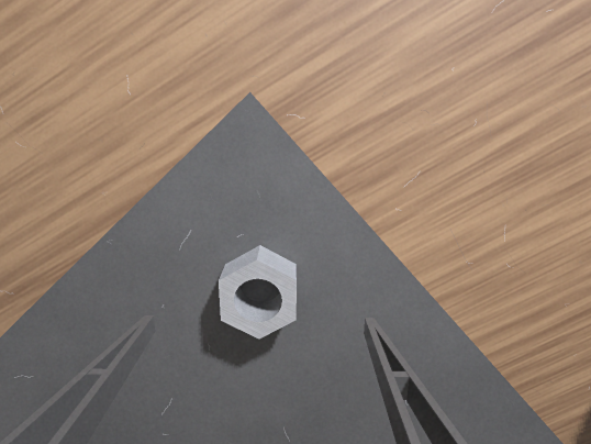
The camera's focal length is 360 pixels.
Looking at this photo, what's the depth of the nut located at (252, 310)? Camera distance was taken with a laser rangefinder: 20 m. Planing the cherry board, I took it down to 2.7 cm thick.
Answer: 20 m can't be right. It looks like about 19.7 cm.
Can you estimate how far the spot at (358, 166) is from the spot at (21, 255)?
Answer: That's roughly 18.6 cm.
